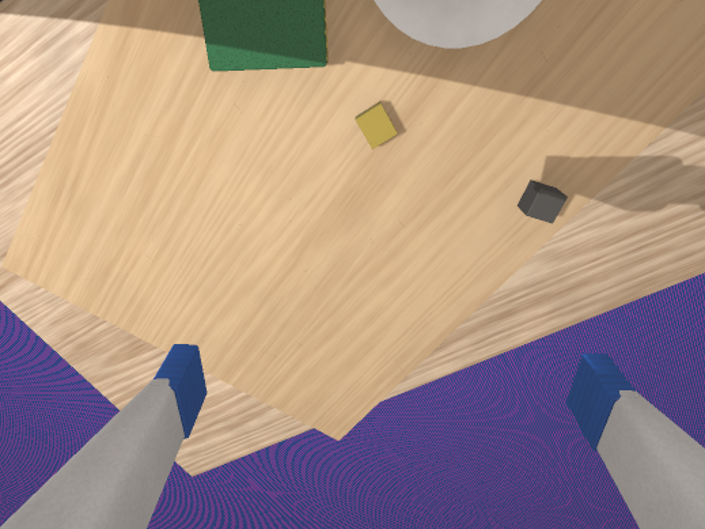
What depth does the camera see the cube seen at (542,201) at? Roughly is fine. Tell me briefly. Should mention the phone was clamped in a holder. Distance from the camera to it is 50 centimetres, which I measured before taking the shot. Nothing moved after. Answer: It's 50 centimetres, as stated.
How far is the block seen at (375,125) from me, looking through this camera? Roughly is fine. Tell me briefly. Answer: 48 centimetres.
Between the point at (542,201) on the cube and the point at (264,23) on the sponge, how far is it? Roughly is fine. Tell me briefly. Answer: 34 centimetres
